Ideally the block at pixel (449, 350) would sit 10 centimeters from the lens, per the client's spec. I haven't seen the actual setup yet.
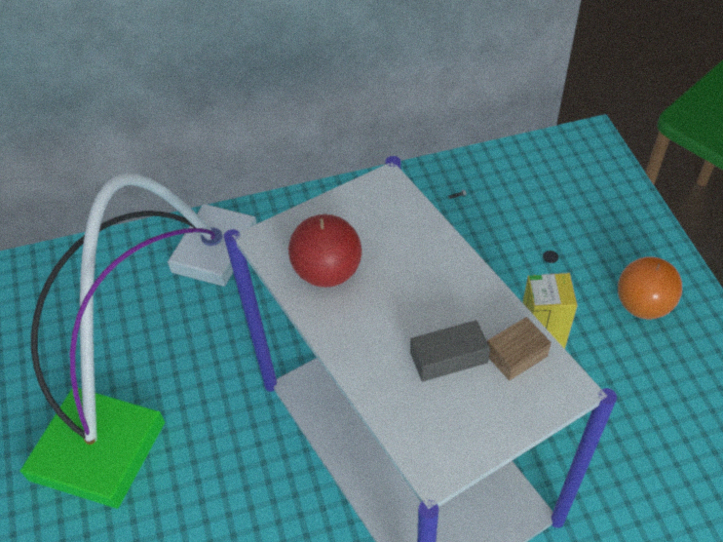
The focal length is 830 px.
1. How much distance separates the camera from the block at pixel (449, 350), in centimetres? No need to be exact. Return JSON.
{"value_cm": 68}
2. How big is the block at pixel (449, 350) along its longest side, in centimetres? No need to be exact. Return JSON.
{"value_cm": 6}
